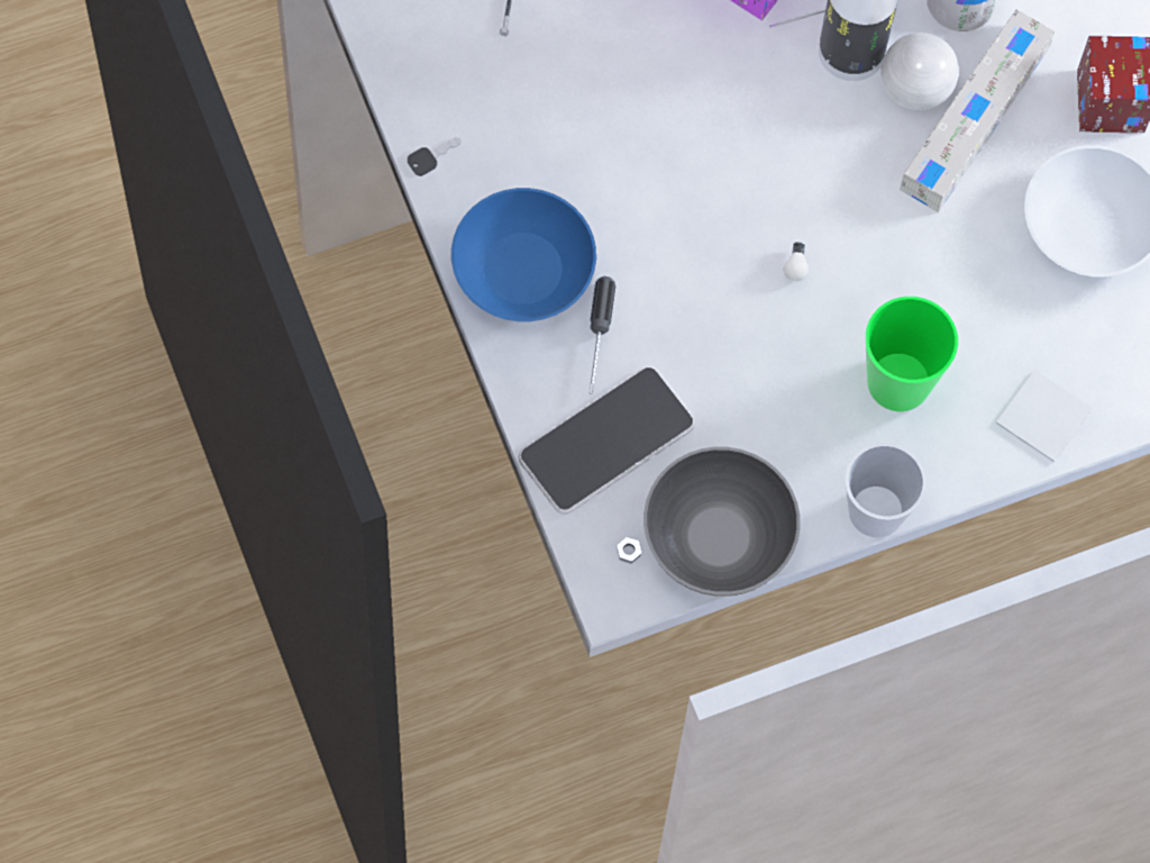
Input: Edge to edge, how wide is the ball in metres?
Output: 0.07 meters
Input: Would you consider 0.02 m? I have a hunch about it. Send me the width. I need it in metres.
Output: 0.07 meters
